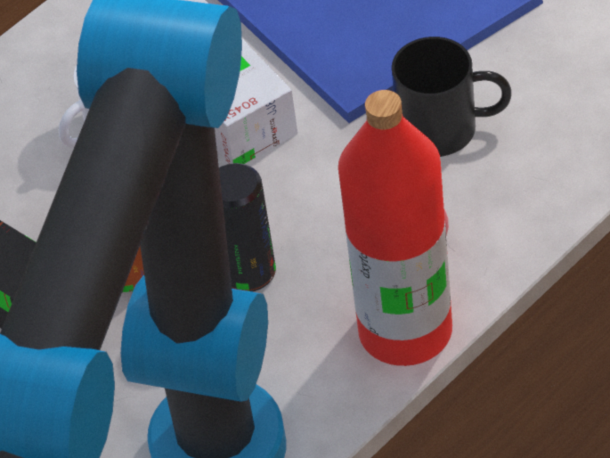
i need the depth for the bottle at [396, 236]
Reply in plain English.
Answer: In camera coordinates, the bottle at [396, 236] has a depth of 207 cm.
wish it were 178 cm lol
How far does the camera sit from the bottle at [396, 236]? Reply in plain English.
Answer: The camera sees the bottle at [396, 236] at a depth of 207 cm.
